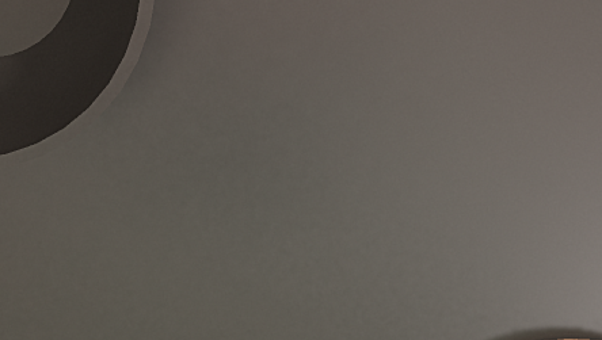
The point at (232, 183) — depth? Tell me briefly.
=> The distance between the lens and the point at (232, 183) is 22.5cm.
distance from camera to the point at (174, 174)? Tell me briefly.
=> The depth of the point at (174, 174) is 22.3cm.
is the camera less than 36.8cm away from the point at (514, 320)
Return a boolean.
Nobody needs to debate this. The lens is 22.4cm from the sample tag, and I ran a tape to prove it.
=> True
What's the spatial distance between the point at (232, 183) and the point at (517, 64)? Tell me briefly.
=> A string stretched from the point at (232, 183) to the point at (517, 64) would measure 7.7cm.
